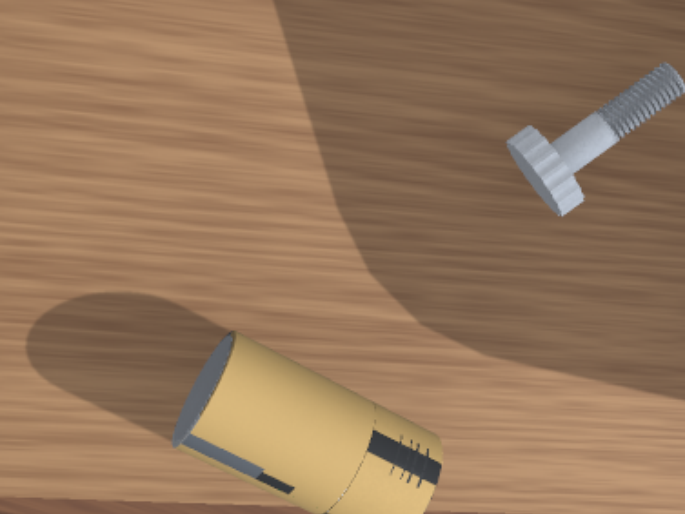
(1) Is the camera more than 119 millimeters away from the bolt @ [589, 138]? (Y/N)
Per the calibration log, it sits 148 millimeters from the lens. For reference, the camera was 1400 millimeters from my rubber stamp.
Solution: Y
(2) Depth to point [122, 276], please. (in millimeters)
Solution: 156 millimeters.
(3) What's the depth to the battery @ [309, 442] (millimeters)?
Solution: Depth: 146 millimeters.
